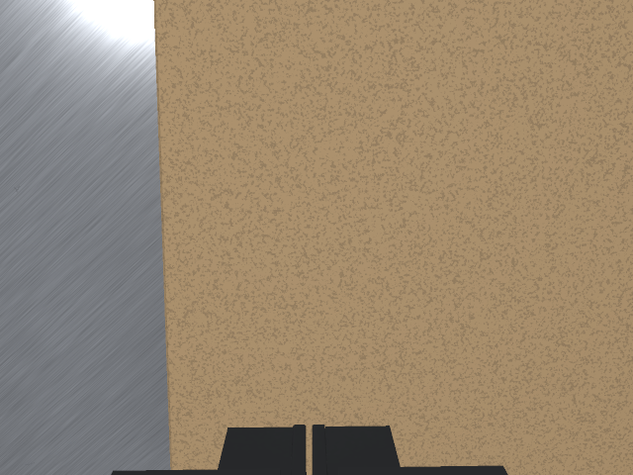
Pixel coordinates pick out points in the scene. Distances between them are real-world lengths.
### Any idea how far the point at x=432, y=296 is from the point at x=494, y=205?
Around 0.03 metres.

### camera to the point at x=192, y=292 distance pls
Roughly 0.148 metres from the viewpoint.

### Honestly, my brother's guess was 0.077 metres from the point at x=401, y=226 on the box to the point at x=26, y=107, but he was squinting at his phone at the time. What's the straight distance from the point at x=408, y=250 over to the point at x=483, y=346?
My estimate is 0.036 metres.

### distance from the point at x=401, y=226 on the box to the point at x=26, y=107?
About 0.115 metres apart.

